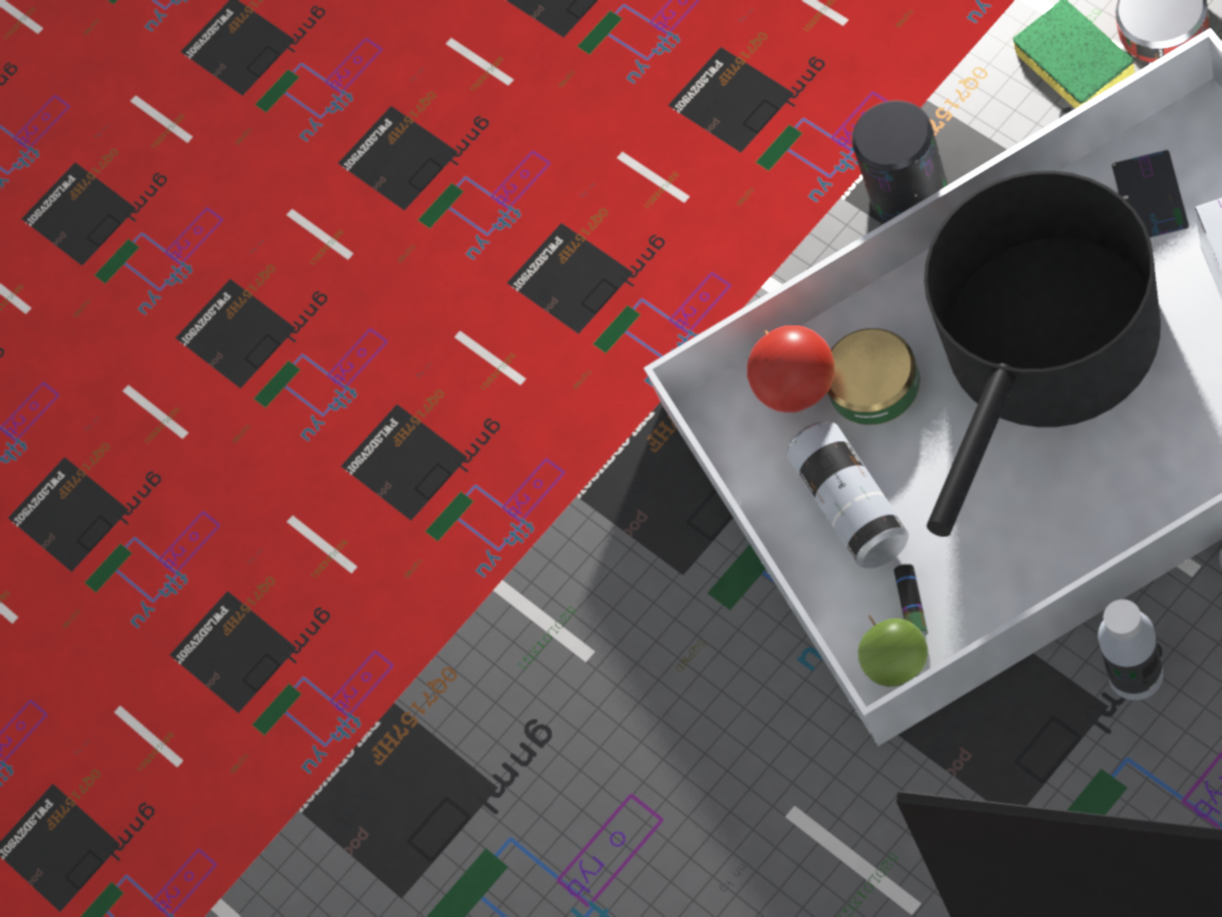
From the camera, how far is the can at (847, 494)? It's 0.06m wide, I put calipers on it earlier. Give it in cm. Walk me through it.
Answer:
True size ≈ 6.0 cm (your figure)
Edges: (822, 510), (871, 478)
Apparent size = √((871 − 822)² + (510 − 478)²) = 59 px
Focal length ≈ 3040 px
Distance from the camera = focal length × true size ÷ apparent size = 3040 × 6.0 ÷ 59 = 309.2 cm
